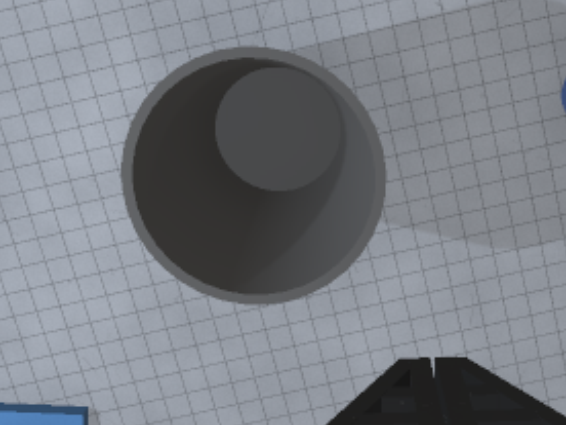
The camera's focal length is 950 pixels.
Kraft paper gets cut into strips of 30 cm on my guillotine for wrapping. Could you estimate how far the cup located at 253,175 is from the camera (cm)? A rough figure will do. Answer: Roughly 34 cm.
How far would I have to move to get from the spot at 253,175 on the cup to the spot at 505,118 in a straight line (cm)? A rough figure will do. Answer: Roughly 9 cm.
